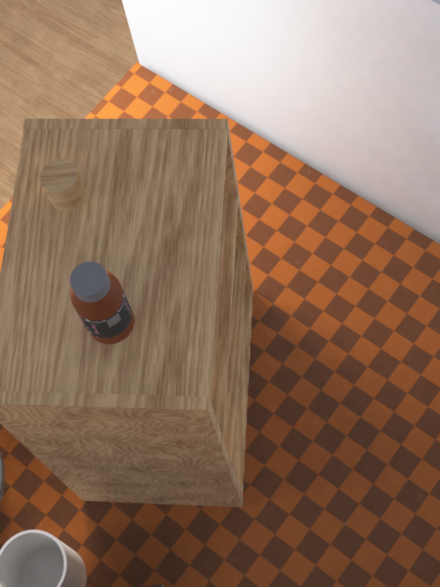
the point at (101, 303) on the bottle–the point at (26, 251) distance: 14.5 centimetres.
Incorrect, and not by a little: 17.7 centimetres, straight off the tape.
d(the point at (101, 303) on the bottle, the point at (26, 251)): 17.7 centimetres.
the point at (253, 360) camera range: 154.7 centimetres.
